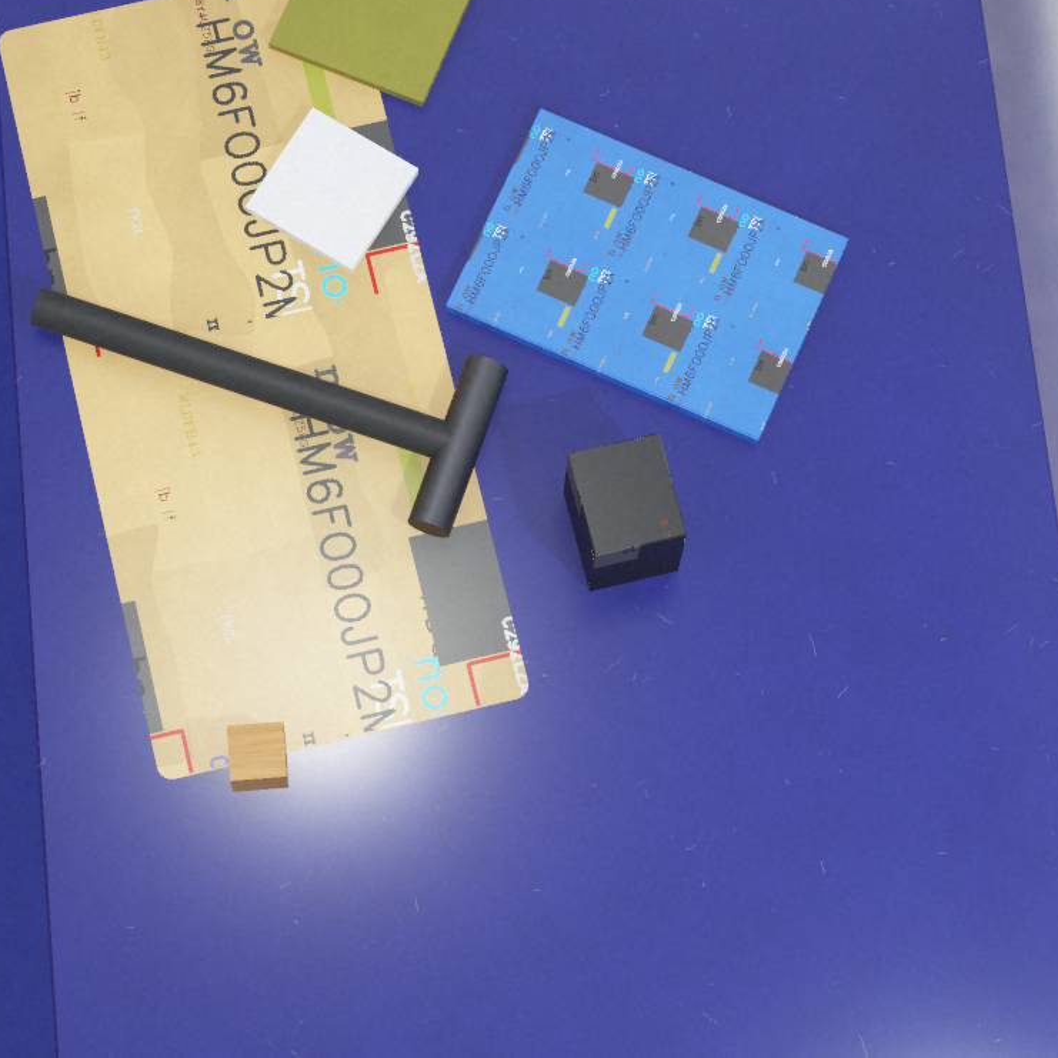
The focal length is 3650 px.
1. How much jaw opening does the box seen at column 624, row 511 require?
0.2 feet.
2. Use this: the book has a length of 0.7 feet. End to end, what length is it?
0.7 feet.
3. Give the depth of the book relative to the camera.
7.6 feet.
